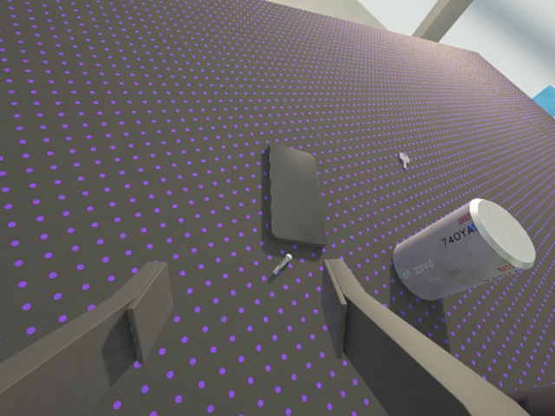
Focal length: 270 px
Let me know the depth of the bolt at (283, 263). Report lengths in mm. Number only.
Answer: 261
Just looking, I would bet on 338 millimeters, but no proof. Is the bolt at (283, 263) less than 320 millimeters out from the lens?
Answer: Yes.
